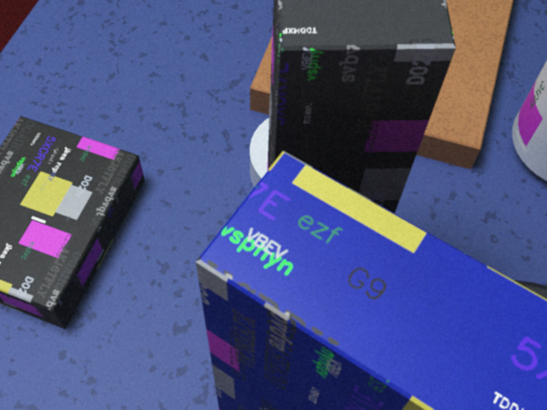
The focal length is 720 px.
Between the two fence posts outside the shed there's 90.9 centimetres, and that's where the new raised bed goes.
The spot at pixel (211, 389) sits 32.8 centimetres from the camera.
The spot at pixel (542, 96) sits 35.4 centimetres from the camera.
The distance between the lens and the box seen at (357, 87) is 19.5 centimetres.
